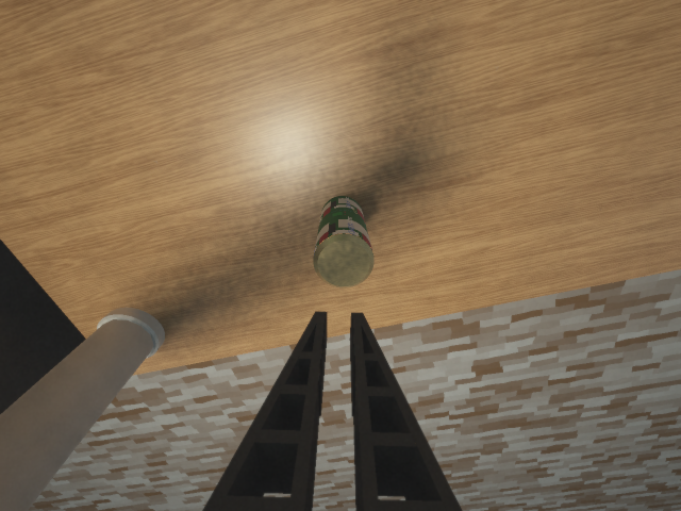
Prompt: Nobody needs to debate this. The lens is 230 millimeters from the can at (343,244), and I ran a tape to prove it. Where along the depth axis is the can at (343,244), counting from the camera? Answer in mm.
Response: 230 millimeters.

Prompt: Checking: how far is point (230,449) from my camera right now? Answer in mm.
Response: Approx. 1793 millimeters.

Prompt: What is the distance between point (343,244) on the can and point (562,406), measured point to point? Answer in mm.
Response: Approx. 2107 millimeters.

